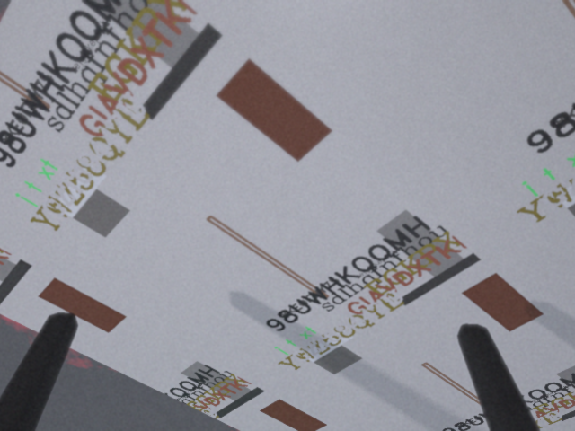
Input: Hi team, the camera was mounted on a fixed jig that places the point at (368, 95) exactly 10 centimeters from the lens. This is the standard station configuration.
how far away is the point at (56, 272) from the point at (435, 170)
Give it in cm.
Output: 10.1 cm
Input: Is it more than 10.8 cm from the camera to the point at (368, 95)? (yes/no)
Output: no
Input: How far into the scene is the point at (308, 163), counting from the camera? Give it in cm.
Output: 11 cm
